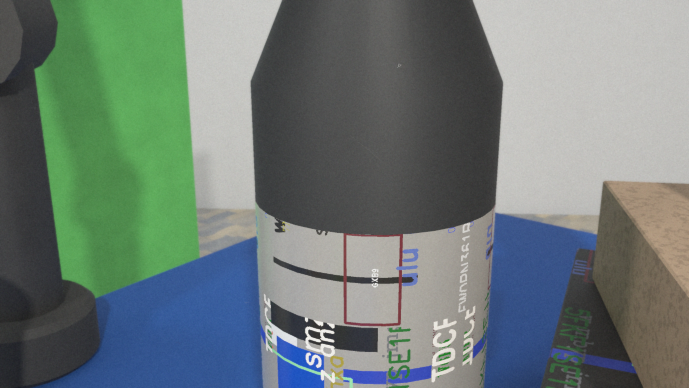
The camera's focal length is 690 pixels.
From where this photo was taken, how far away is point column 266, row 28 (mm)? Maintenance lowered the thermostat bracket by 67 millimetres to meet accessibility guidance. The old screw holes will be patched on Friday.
2687 millimetres
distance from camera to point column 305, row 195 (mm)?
188 millimetres
